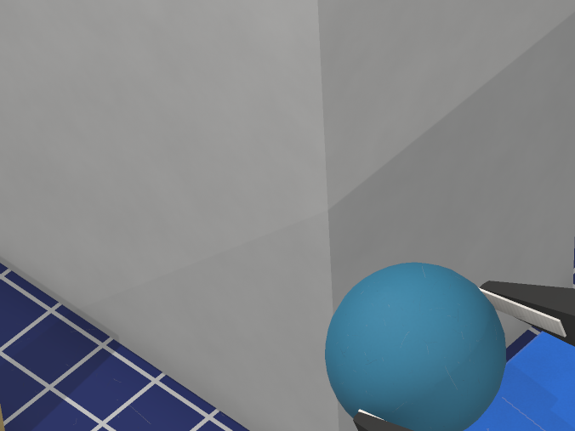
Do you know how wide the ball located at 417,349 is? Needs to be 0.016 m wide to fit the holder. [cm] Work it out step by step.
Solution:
Distance ≈ 109.5 cm
Edges: (329, 326), (505, 368)
Span in pixels = √((505 - 329)² + (368 - 326)²) = 181 px
Focal length ≈ 3010 px
Actual span = distance × span in pixels / focal length = 109.5 × 181 / 3010 = 6.6 cm
